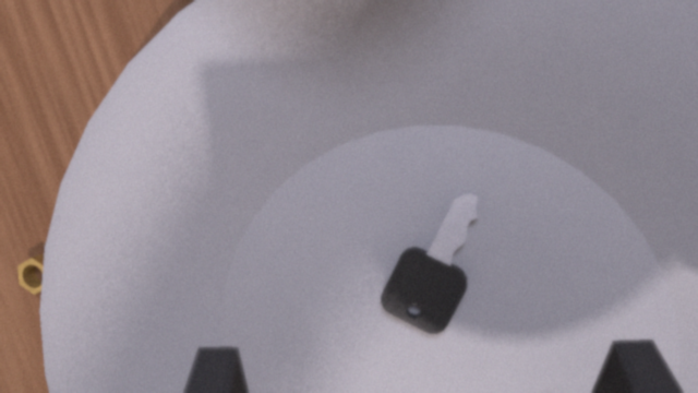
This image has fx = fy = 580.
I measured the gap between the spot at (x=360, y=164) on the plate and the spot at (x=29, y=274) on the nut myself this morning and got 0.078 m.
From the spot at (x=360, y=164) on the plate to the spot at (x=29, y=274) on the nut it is 0.078 m.
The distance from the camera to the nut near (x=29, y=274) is 0.127 m.
